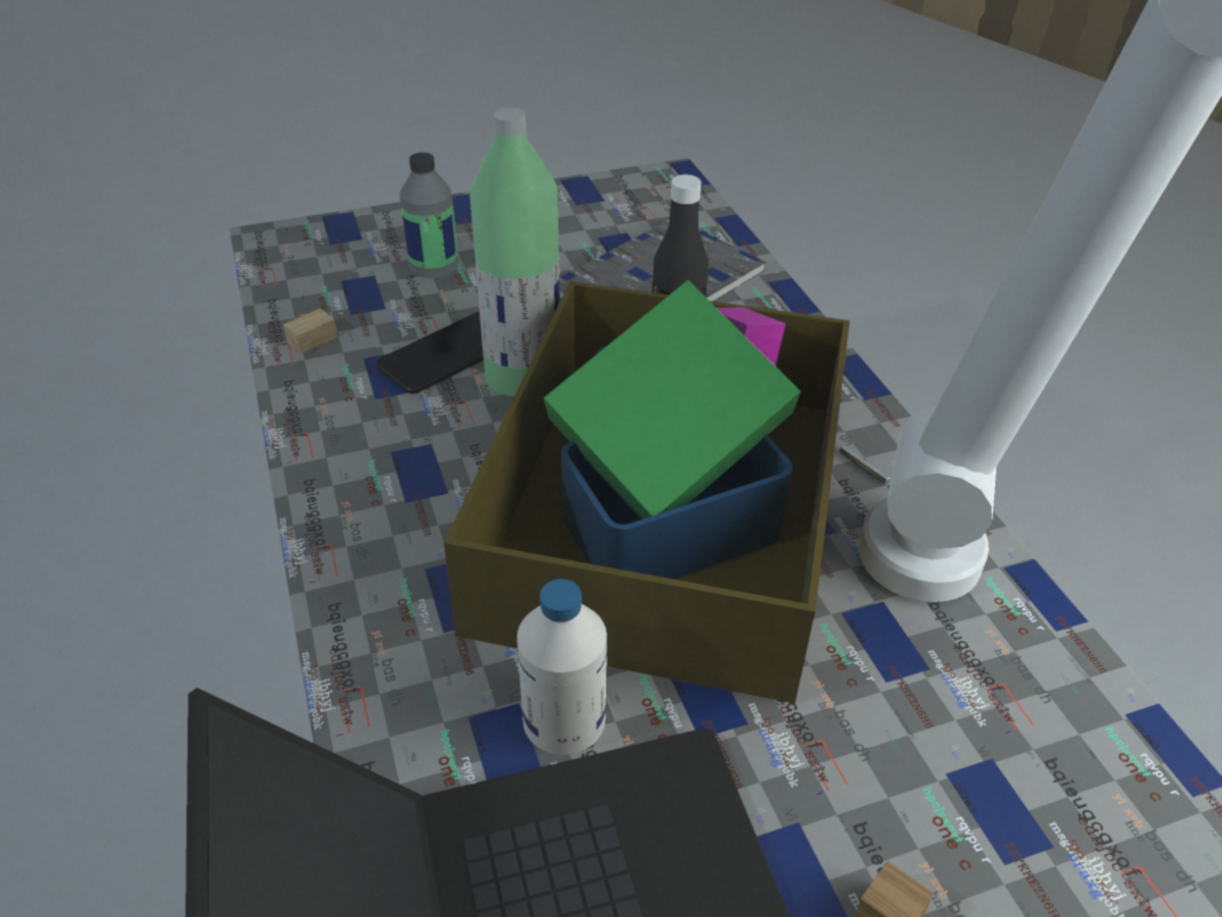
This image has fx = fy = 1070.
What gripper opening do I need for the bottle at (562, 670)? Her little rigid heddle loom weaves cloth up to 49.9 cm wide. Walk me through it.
Distance ≈ 80.4 cm
Edges: (519, 666), (605, 666)
Apparent size = 605 - 519 = 86 px
True size = distance * apparent size / focal length = 80.4 * 86 / 1070 = 6.5 cm
